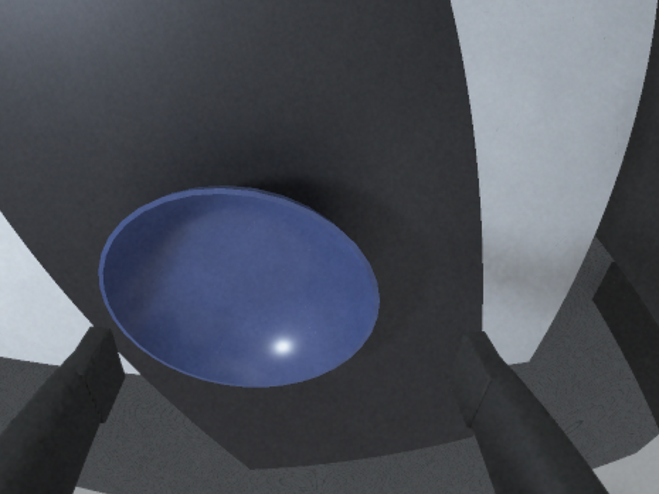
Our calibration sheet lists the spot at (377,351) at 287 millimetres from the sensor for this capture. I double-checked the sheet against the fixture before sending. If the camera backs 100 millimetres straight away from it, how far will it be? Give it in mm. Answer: 387
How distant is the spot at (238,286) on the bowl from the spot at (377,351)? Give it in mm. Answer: 118
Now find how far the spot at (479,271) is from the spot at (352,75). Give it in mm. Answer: 146
